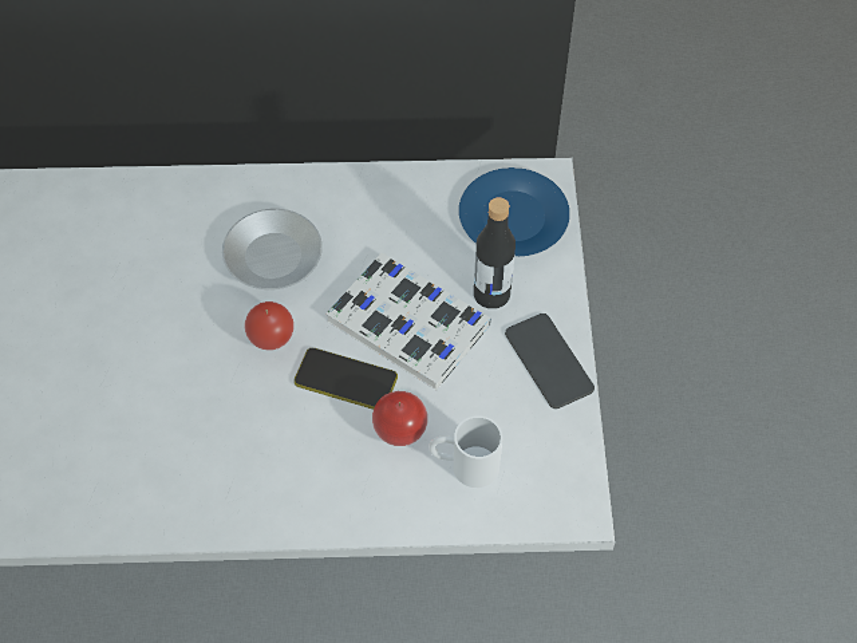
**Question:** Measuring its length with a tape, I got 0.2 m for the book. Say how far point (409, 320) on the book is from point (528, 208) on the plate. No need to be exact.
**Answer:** 0.3 m

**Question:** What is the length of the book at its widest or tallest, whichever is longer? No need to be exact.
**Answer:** 0.2 m

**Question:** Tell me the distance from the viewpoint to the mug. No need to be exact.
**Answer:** 1.9 m

